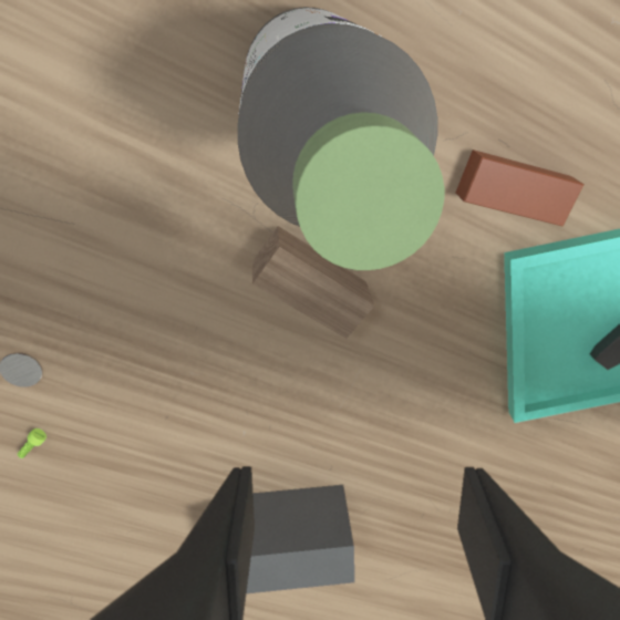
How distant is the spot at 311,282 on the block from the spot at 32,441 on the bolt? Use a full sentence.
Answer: Measured in 3D, the distance from the spot at 32,441 on the bolt to the spot at 311,282 on the block is 0.2 m.
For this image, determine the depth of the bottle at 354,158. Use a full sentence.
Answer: The depth of the bottle at 354,158 is 0.11 m.
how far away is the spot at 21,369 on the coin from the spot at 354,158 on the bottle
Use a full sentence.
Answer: The vector from the spot at 354,158 on the bottle to the spot at 21,369 on the coin has a length of 0.29 m.
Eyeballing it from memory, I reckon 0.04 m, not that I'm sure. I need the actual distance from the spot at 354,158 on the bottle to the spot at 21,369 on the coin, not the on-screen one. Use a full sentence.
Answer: Taking depth into account, the spot at 354,158 on the bottle and the spot at 21,369 on the coin are 0.29 m apart.
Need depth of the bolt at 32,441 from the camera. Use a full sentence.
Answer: The camera is separated from the bolt at 32,441 by 0.35 m.
